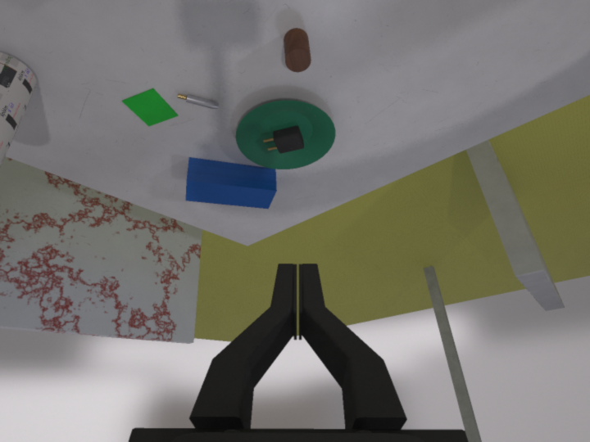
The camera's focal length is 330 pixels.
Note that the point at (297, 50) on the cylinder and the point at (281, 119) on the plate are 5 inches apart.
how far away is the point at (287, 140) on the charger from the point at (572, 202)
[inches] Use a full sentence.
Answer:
In the real scene, the point at (287, 140) on the charger and the point at (572, 202) are separated by 91 inches, point to point.
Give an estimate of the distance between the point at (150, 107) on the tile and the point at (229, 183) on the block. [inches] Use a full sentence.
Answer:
Measured in 3D, the distance from the point at (150, 107) on the tile to the point at (229, 183) on the block is 5.9 inches.
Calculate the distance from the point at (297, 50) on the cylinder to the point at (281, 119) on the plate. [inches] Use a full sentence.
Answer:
In the real scene, the point at (297, 50) on the cylinder and the point at (281, 119) on the plate are separated by 5 inches, point to point.
